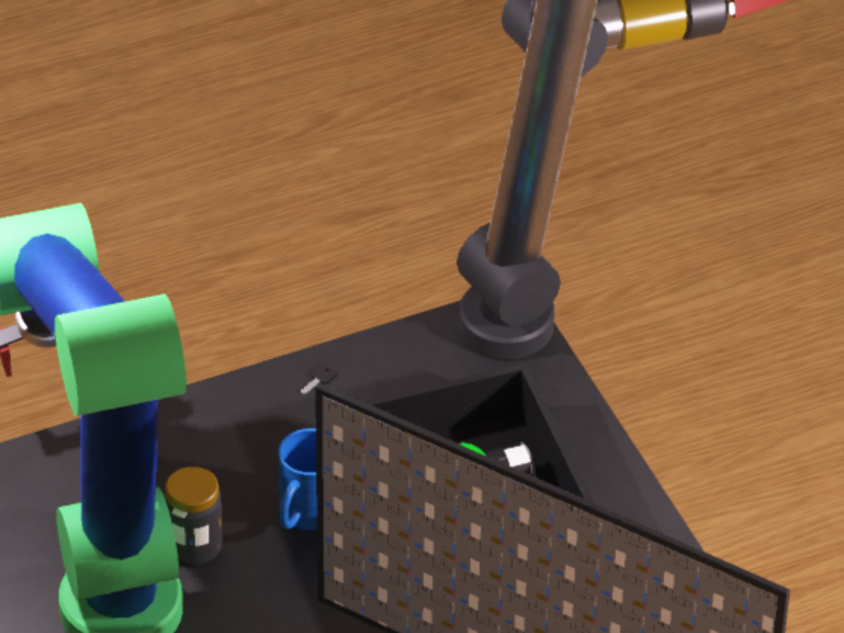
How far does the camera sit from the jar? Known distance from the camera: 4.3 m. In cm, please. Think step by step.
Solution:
Depth ~ 430.0 cm, as given
No estimate is needed, so the answer is 430.0 cm.
